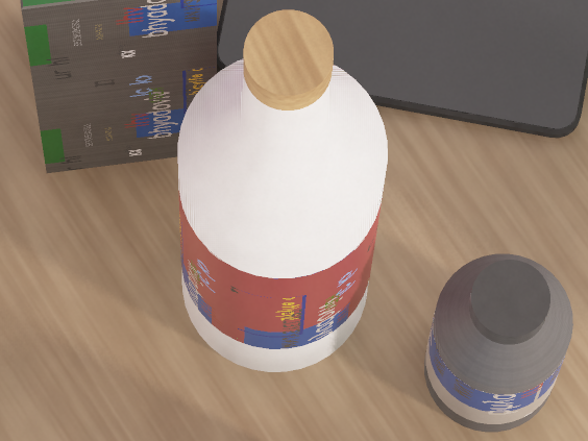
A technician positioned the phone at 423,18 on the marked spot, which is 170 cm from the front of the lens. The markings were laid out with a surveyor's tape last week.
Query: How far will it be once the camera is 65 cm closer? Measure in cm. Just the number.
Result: 105
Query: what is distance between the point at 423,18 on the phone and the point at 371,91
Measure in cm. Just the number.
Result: 4
